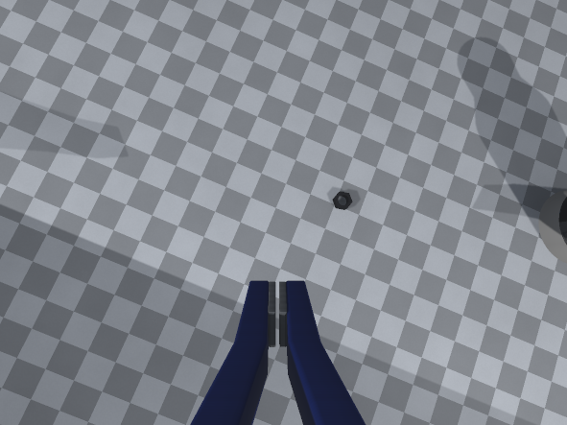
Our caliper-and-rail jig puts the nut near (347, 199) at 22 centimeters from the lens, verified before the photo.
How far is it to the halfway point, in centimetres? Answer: Going by the figure you gave, it's 11 cm.
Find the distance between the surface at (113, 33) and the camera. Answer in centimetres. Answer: 22.1 cm.
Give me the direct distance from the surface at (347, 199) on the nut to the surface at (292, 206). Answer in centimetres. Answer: 3.4 cm
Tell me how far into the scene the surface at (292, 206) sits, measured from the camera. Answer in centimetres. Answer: Depth: 21.9 cm.
